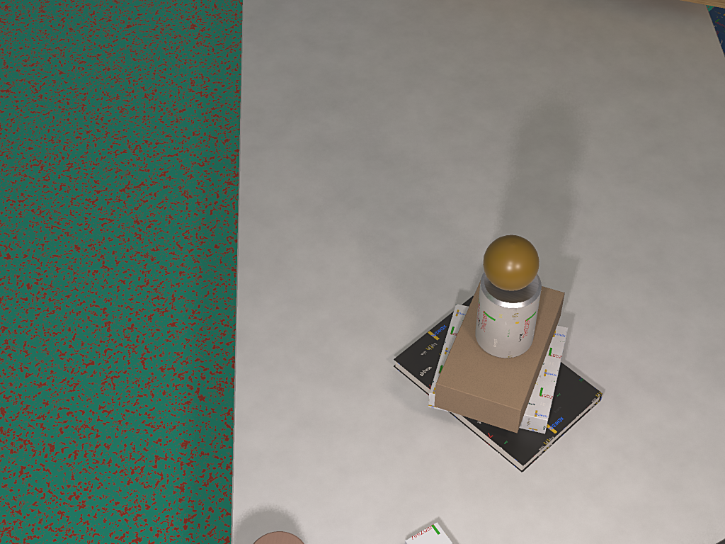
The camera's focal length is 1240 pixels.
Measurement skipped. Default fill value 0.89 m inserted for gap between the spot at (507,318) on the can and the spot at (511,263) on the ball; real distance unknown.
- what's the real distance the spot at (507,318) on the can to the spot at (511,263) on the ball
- approximately 0.08 m
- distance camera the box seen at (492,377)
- approximately 1.54 m
